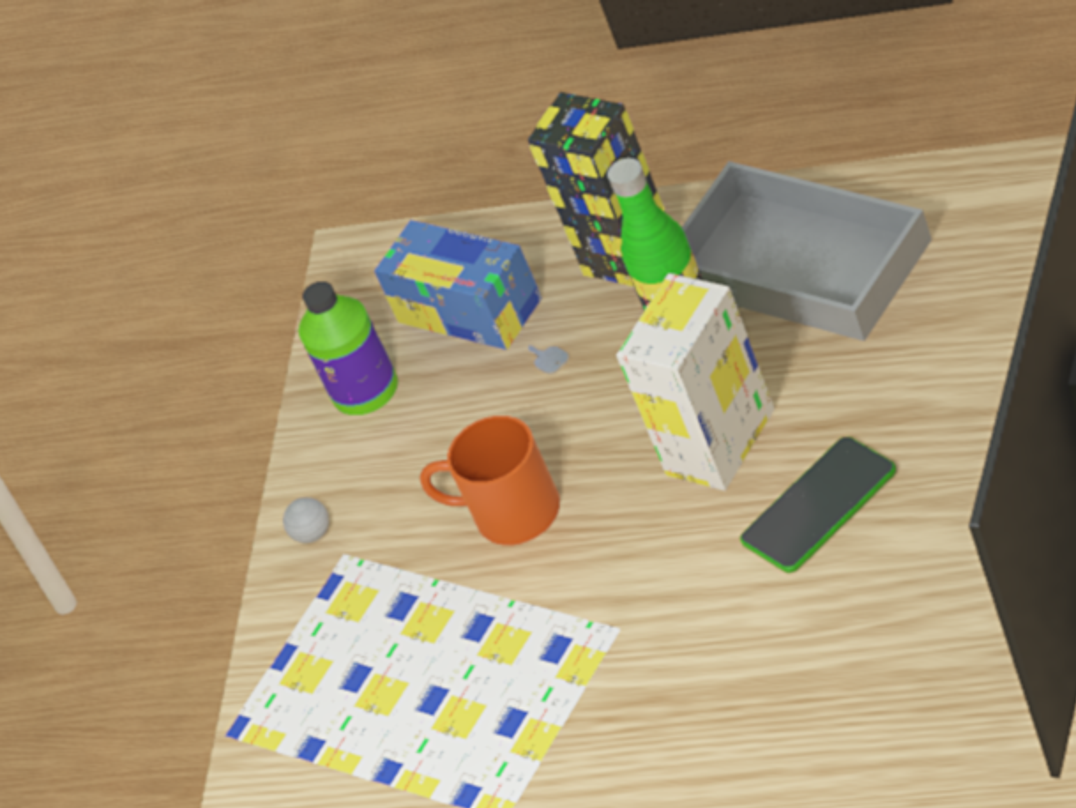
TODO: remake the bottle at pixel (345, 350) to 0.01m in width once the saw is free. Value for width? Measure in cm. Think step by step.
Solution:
Distance from the camera ≈ 346.8 cm
Opposite edges: (313, 361), (375, 330)
Span in pixels = √((375 − 313)² + (361 − 330)²) = 69 px
Focal length ≈ 3760 px
Real span = distance from the camera × span in pixels / focal length = 346.8 × 69 / 3760 = 6.4 cm
